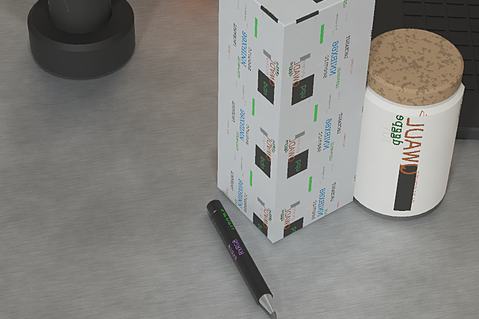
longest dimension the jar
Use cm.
13.9 centimetres

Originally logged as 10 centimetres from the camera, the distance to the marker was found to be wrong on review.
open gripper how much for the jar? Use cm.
6.8 centimetres

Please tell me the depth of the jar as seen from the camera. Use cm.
91 centimetres

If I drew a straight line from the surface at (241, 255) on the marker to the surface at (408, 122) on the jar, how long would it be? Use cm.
15.2 centimetres

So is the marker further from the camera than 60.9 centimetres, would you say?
yes

